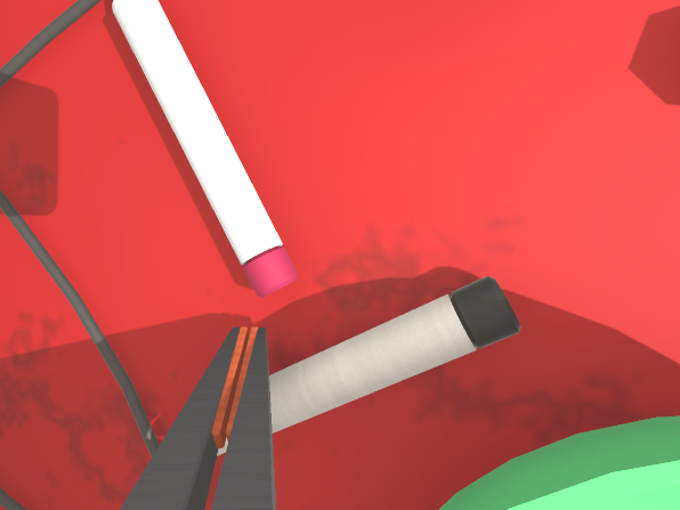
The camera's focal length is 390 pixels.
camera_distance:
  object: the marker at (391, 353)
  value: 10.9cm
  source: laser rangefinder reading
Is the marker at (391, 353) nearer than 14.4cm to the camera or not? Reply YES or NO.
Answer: YES
